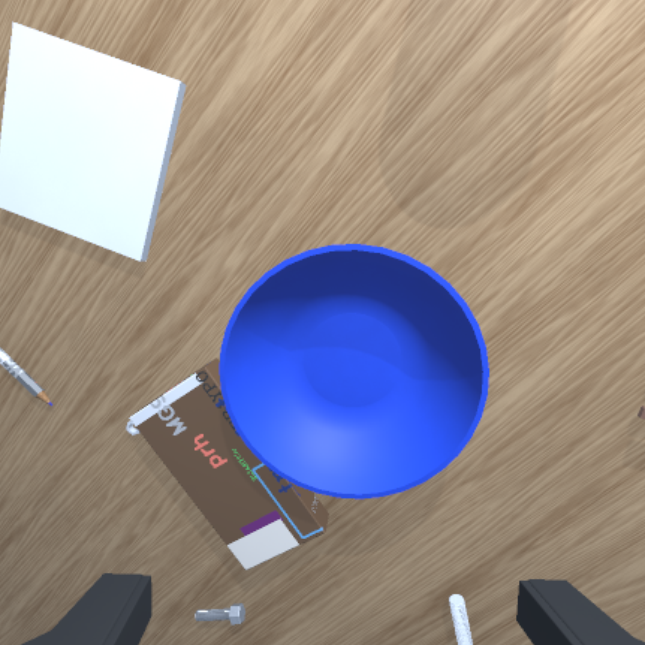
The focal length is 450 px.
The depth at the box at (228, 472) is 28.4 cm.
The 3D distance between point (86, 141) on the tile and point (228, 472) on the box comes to 21.8 cm.
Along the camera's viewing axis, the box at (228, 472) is 28.4 cm out.
